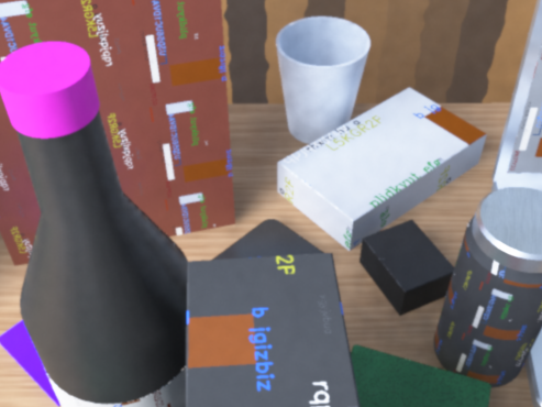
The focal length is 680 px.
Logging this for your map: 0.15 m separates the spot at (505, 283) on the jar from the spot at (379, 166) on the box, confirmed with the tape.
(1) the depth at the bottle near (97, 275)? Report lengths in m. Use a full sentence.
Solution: Along the camera's viewing axis, the bottle near (97, 275) is 0.189 m out.
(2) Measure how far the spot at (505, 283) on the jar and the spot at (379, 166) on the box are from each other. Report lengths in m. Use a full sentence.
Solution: A string stretched from the spot at (505, 283) on the jar to the spot at (379, 166) on the box would measure 0.15 m.
